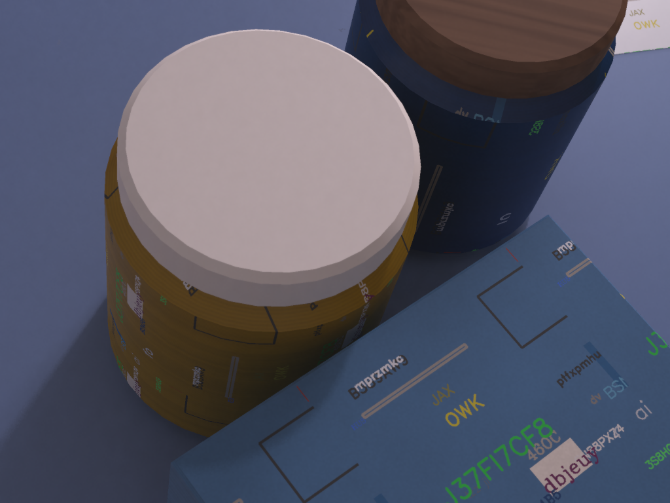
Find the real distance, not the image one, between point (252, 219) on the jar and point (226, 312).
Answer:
The 3D distance between point (252, 219) on the jar and point (226, 312) comes to 0.024 meters.
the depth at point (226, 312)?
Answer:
Seen from the camera, point (226, 312) lies at a depth of 0.288 meters.
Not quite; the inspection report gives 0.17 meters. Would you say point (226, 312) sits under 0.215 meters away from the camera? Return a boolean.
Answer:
True
